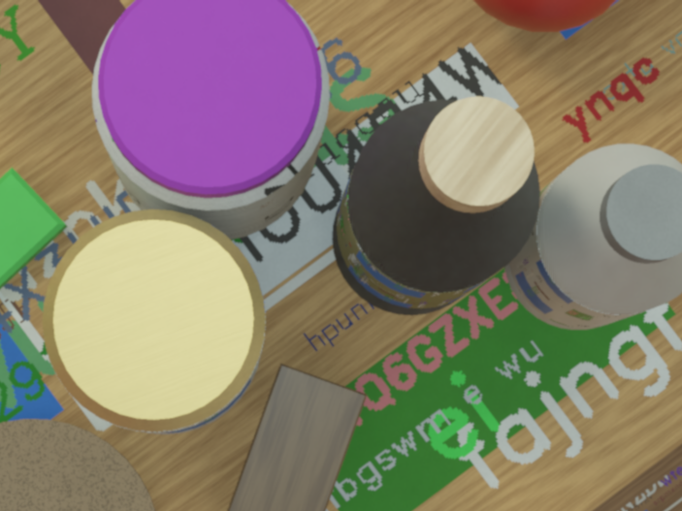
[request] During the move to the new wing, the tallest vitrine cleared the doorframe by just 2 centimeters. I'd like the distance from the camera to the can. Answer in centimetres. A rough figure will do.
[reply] Roughly 68 centimeters
